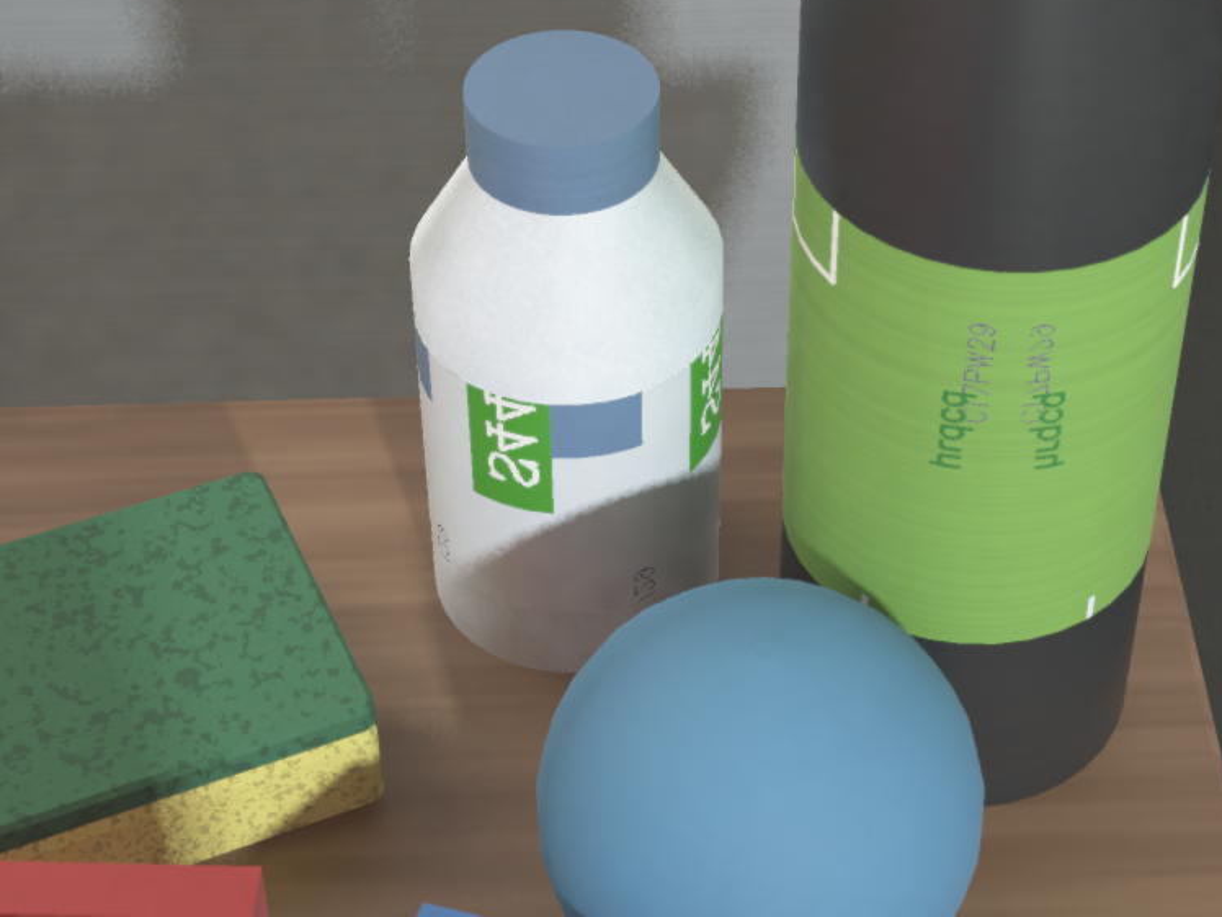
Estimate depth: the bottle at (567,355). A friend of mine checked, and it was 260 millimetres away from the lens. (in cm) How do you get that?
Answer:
Depth = 26.0 cm, as given
So the depth is 26.0 cm.
